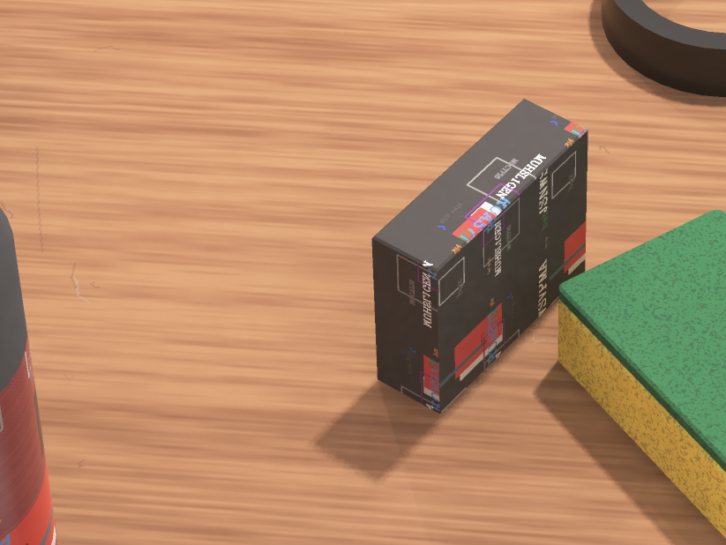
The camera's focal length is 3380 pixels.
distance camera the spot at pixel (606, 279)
around 1158 mm
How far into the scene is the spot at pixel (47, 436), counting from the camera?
around 1166 mm
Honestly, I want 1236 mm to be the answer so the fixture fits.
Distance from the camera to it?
around 1166 mm
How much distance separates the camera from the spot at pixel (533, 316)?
around 1194 mm
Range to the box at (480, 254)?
around 1139 mm
